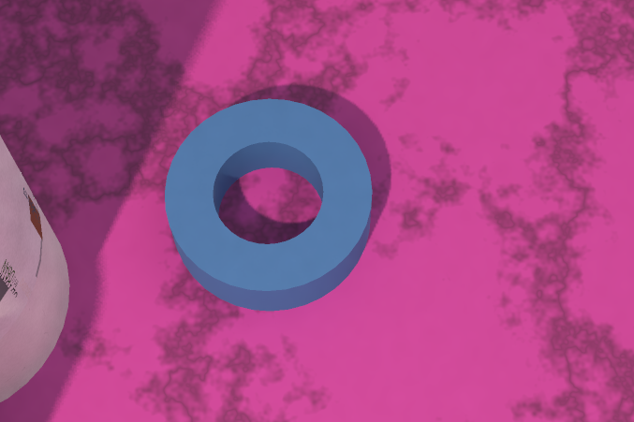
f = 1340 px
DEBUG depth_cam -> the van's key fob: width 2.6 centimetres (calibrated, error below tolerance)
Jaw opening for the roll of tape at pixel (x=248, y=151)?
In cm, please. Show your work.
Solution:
Distance ≈ 38.8 cm
Endpoints: (165, 205), (371, 205)
Size in the image = 371 - 165 = 206 px
Physical size = distance × size in the image / focal length = 38.8 × 206 / 1340 = 6.0 cm
